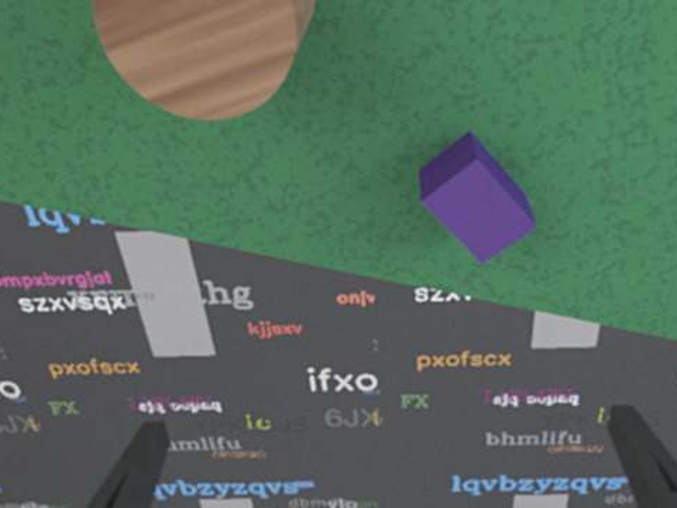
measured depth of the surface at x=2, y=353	11.2in.
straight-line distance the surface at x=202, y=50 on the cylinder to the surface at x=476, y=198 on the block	3.7in.
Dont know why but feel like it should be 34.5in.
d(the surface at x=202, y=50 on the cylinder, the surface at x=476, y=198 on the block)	3.7in.
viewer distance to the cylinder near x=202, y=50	6.2in.
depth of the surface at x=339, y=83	8.2in.
